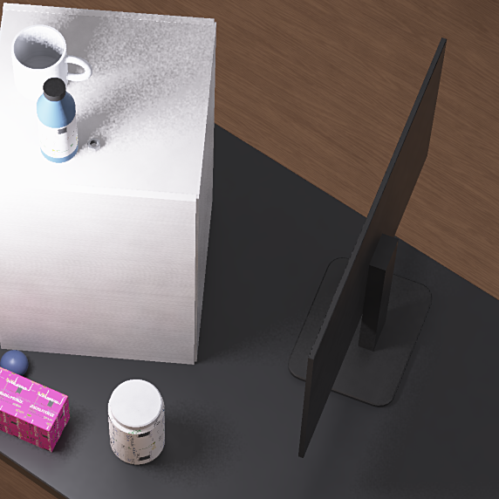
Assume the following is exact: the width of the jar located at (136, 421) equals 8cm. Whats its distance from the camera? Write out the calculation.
Real span: about 8.0 cm (from the question)
Opposite edges: (109, 421), (164, 421)
Span in pixels = 164 - 109 = 55 px
Focal length: about 2600 px
Distance = focal length * real span / span in pixels = 2600 * 8.0 / 55 = 378.2 cm
